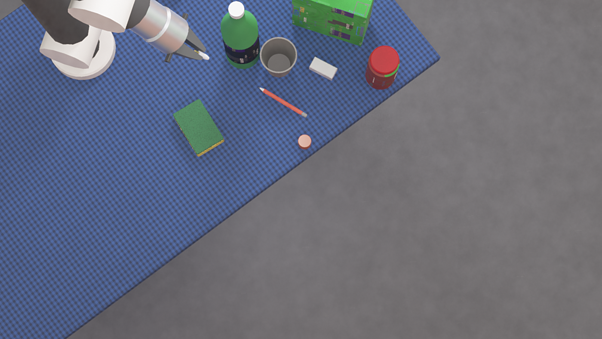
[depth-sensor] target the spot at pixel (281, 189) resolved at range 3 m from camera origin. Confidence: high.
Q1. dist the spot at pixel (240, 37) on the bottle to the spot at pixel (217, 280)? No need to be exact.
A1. 1 m.

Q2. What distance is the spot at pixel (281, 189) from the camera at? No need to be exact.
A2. 3 m.

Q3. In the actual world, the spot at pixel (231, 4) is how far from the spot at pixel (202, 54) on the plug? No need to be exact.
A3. 0.1 m.

